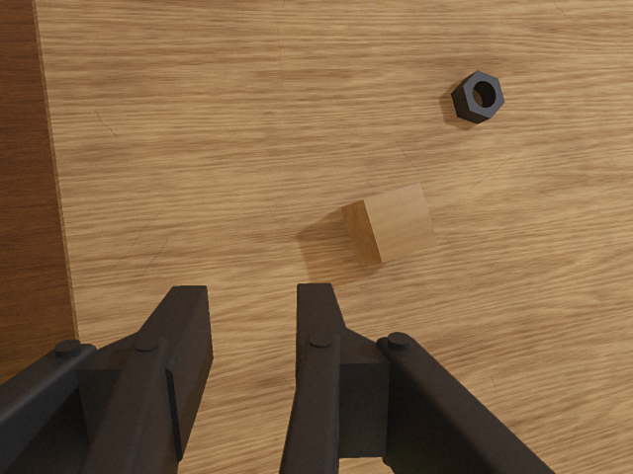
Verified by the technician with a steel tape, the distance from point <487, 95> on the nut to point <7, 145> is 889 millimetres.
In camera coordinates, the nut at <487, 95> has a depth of 302 millimetres.
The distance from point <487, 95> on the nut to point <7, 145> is 889 millimetres.
